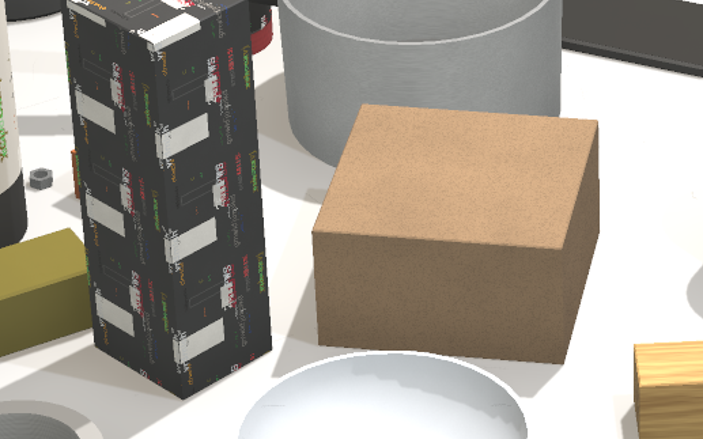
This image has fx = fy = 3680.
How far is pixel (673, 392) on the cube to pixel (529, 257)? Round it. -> 0.1 metres
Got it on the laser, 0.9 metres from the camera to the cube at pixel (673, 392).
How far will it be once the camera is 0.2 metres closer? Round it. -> 0.7 metres
